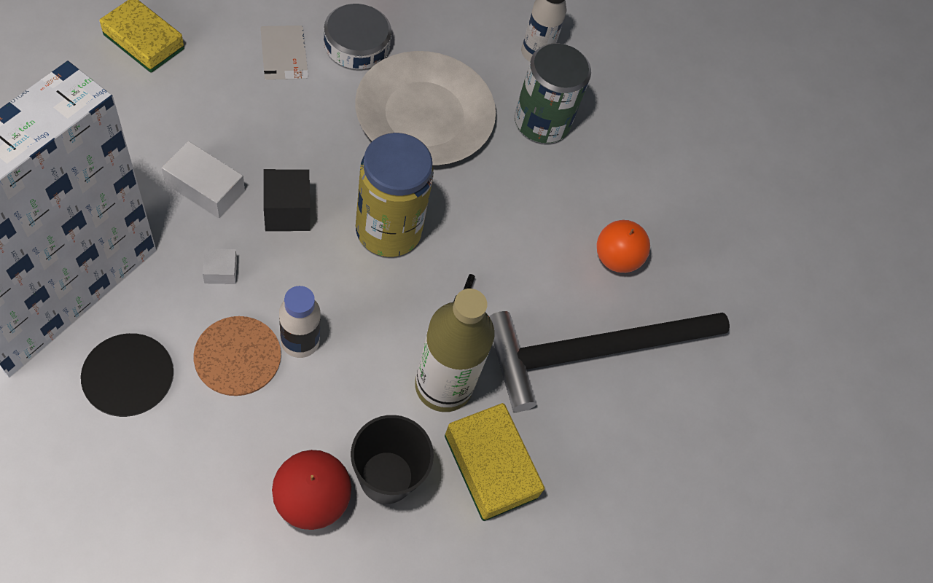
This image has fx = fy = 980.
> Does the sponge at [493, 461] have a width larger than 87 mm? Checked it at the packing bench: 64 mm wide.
No.
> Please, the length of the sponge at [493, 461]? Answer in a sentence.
The span of the sponge at [493, 461] along its longest direction is 95 mm.
